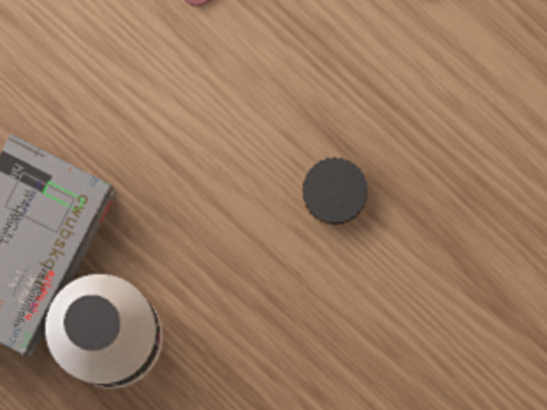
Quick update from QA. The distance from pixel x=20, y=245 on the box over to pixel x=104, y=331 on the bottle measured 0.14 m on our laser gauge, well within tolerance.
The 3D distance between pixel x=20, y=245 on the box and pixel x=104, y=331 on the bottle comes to 0.14 m.
